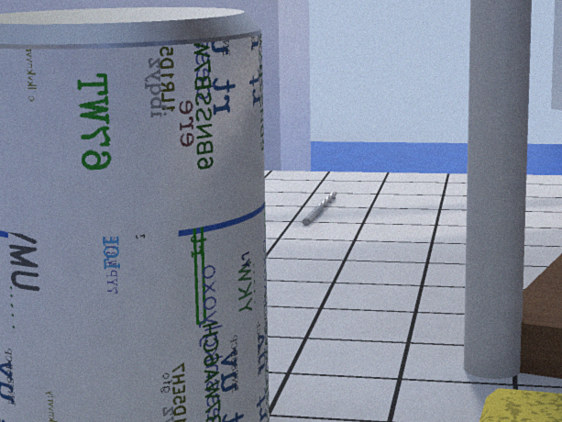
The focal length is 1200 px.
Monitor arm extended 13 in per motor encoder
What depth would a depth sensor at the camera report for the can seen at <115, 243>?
10.3 in

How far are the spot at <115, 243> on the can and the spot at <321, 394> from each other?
4.1 in

